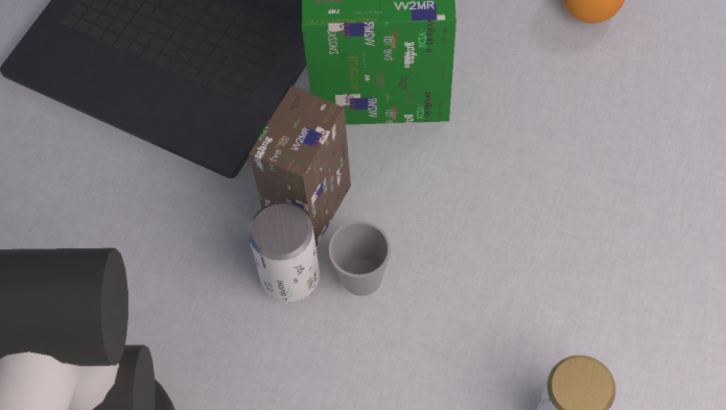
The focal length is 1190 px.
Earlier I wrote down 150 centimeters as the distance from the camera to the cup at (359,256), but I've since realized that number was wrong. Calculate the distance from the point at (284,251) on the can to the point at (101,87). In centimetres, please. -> 37.5 centimeters
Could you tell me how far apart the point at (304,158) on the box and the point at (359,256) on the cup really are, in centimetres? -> 17.5 centimeters
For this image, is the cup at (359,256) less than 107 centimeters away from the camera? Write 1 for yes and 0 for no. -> 0
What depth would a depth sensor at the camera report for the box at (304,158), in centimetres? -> 119.3 centimeters
